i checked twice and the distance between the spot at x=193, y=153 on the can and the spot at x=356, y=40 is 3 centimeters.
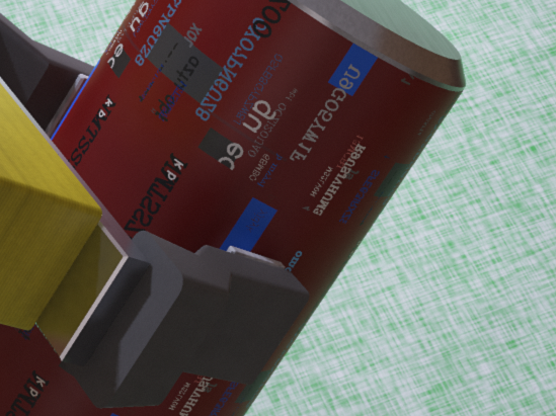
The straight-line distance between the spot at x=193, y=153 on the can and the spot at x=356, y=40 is 3 centimeters.
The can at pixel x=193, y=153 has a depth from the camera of 27 centimeters.
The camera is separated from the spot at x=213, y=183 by 27 centimeters.
